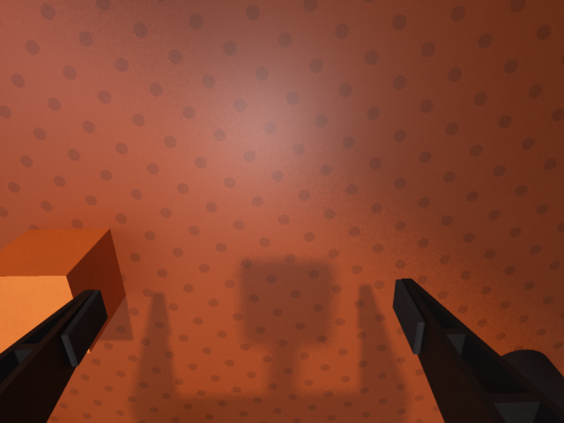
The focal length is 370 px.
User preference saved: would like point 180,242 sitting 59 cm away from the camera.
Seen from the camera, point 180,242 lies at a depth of 15.2 cm.
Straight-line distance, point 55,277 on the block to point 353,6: 12.8 cm.
